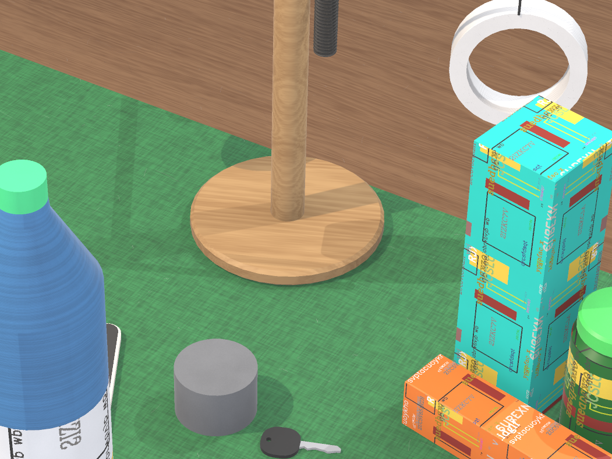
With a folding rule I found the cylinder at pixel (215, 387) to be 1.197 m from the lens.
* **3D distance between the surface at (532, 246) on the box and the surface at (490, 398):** 0.105 m
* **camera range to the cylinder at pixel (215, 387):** 1.197 m
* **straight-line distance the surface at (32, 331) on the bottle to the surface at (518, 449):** 0.316 m
